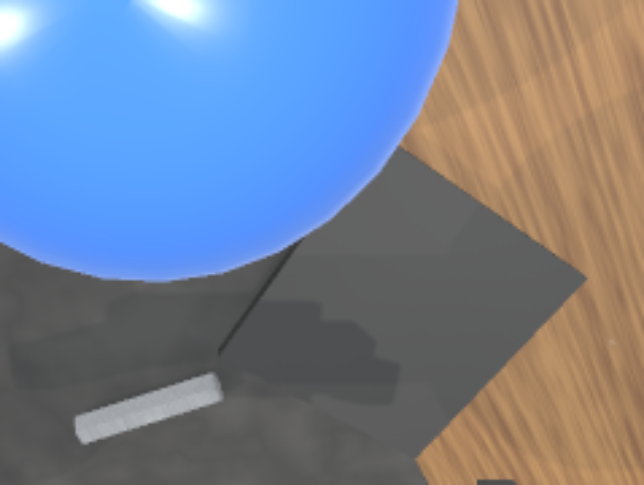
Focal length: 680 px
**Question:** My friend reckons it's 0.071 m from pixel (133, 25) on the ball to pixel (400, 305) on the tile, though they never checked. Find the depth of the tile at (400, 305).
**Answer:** The camera is 0.138 m from the tile at (400, 305).

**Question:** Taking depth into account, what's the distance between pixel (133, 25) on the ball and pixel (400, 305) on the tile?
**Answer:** I get 0.096 m.

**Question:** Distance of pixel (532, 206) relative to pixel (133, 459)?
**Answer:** Estimated: 0.099 m.

